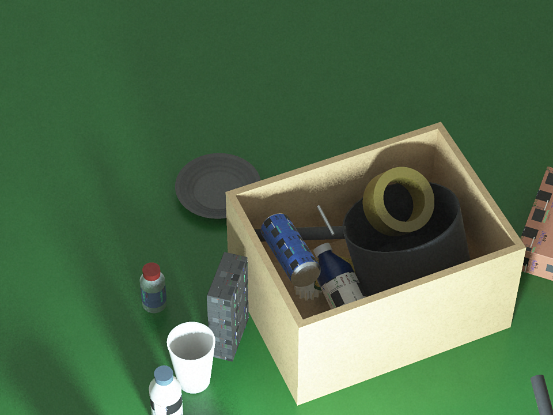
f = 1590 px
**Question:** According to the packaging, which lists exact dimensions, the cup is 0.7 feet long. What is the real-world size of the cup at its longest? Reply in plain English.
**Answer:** 0.7 feet end to end.

